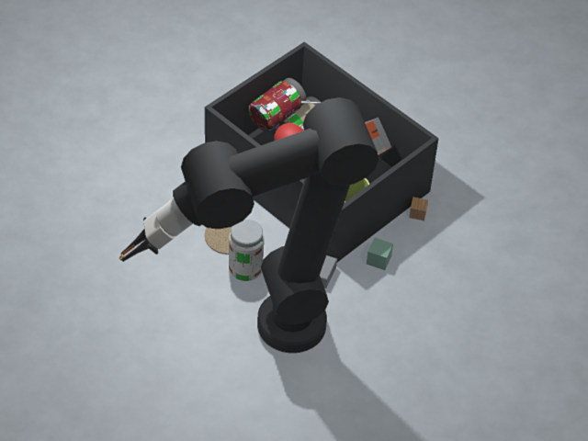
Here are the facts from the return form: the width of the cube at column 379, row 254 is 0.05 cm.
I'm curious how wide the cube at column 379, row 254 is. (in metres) That 0.05 cm doesn't fit this picture. I'd estimate 0.05 m.
